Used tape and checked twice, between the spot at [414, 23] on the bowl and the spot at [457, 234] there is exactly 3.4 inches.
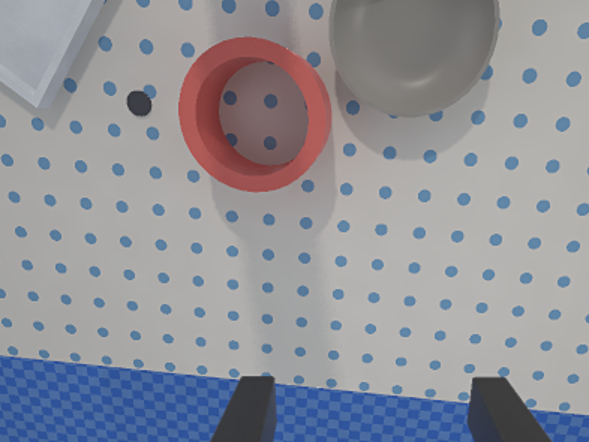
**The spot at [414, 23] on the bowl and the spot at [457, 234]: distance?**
3.4 inches

